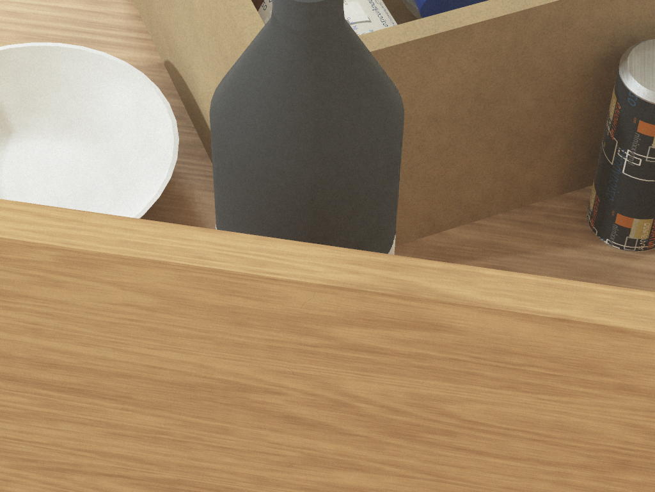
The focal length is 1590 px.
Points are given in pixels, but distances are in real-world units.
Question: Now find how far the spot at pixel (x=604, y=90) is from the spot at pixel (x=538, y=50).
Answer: About 7 centimetres.

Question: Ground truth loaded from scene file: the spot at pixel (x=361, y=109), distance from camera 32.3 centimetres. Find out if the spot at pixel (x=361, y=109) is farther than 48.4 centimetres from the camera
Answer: Nope.

